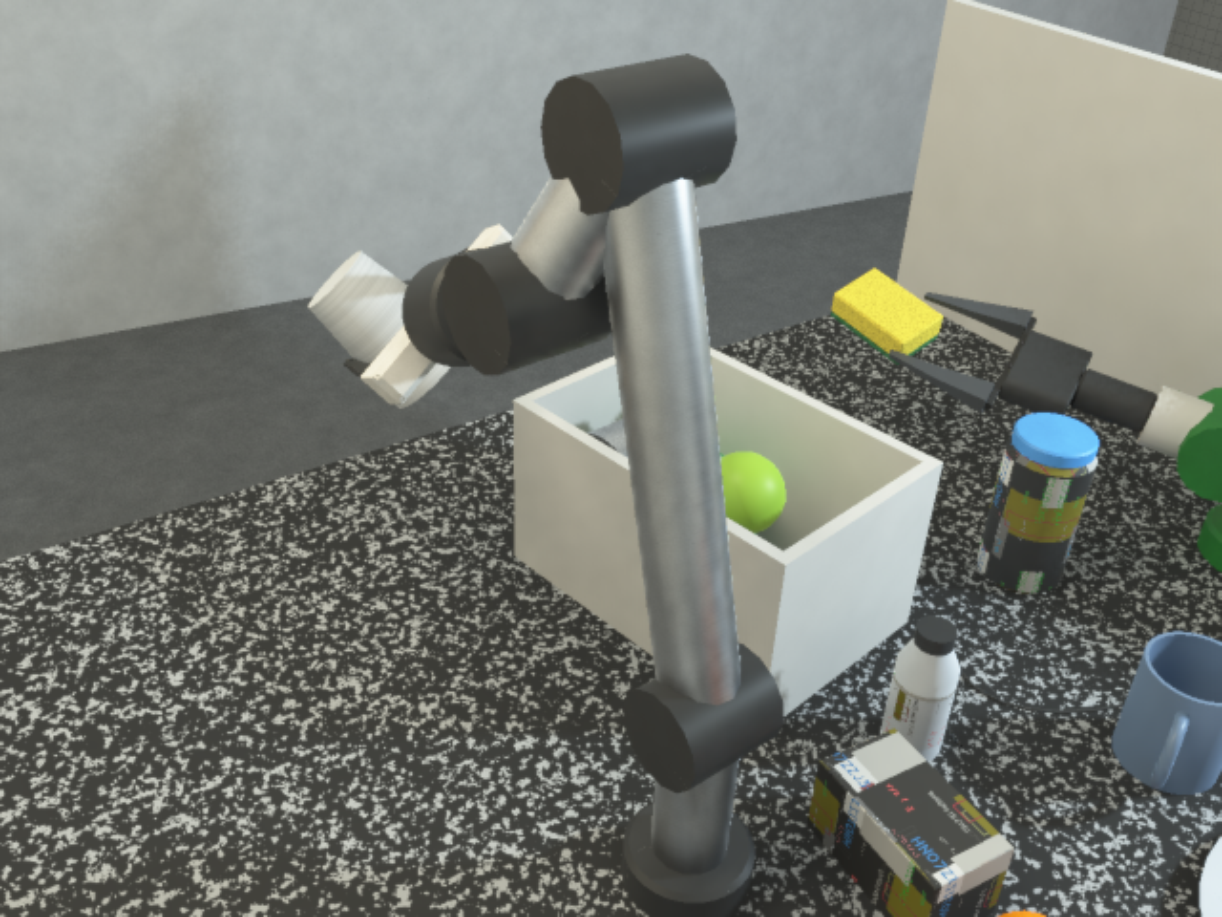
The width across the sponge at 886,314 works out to 68 mm.
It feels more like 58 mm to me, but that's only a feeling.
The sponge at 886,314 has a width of 68 mm.
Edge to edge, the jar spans 75 mm.
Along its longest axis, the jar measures 166 mm.
